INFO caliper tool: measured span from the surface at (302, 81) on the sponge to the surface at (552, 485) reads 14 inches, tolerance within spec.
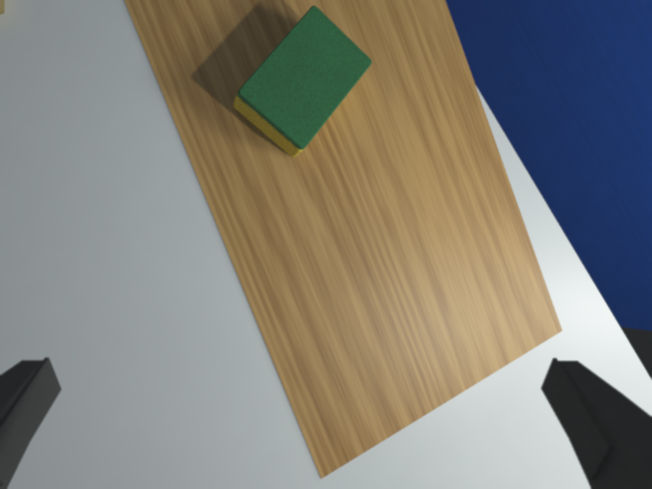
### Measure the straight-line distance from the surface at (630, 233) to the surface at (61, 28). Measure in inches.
about 28.9 inches

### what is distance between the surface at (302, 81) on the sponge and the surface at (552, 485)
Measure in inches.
14 inches

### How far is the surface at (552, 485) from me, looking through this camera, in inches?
about 13.8 inches

